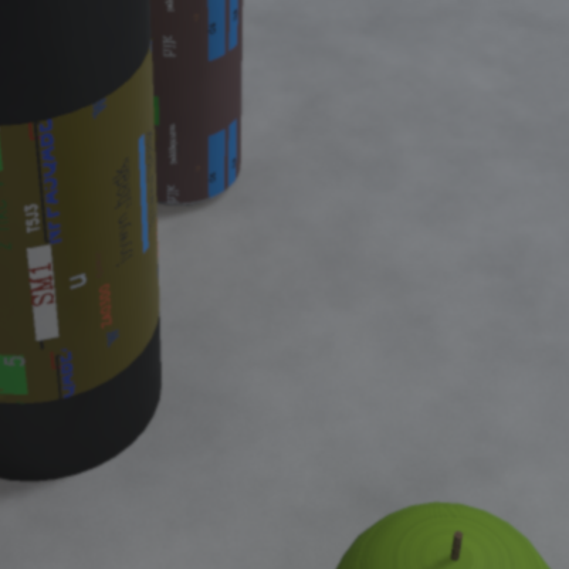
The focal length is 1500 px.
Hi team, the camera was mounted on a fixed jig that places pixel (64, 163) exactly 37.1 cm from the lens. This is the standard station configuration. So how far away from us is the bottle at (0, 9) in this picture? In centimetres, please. 33.5 cm.
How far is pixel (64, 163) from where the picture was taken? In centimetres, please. 37.1 cm.
